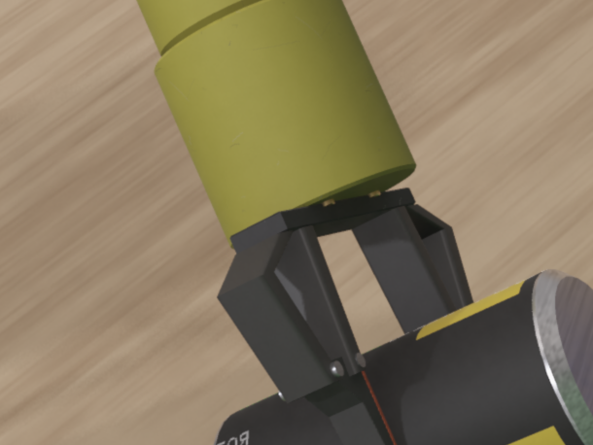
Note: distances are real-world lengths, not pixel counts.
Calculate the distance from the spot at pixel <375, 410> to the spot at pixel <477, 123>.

0.256 m

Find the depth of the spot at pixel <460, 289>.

0.617 m

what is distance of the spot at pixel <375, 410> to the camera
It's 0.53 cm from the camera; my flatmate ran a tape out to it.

Roughly 0.532 m. The 0.53 cm figure must have the wrong number or unit.

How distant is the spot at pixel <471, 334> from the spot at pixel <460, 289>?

0.084 m

